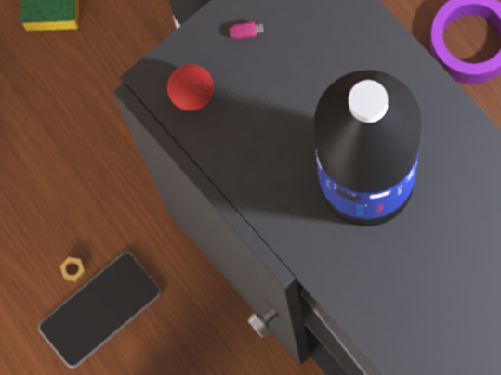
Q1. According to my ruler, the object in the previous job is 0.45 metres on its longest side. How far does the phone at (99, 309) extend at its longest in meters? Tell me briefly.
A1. Along its longest axis, the phone at (99, 309) measures 0.14 metres.

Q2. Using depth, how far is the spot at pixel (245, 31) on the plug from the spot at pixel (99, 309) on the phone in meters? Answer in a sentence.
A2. The distance from the spot at pixel (245, 31) on the plug to the spot at pixel (99, 309) on the phone is 0.66 metres.

